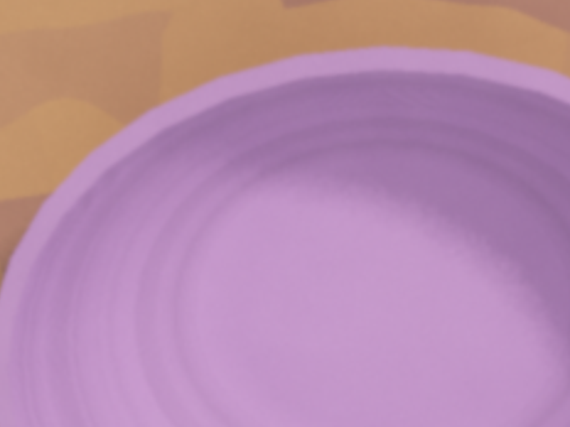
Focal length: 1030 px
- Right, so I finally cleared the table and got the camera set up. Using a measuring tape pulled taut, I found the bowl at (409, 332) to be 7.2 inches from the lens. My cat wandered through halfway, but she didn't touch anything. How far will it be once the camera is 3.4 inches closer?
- 3.8 inches
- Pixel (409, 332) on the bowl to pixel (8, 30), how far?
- 3.3 inches
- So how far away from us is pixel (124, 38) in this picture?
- 6.4 inches
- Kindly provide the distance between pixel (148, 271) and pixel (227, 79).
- 2 inches
